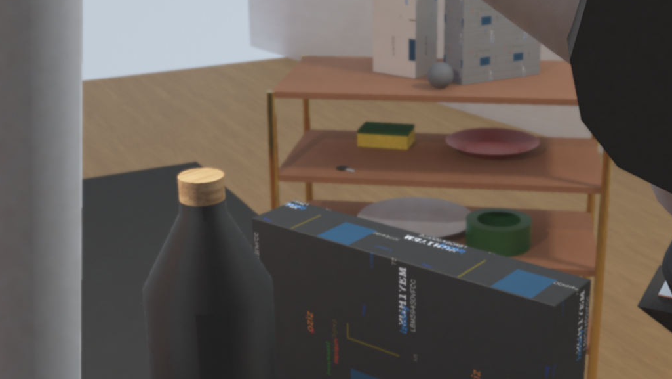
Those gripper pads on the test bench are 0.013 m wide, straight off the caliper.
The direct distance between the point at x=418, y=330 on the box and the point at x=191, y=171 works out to 0.262 m.
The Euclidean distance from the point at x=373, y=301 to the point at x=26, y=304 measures 0.384 m.
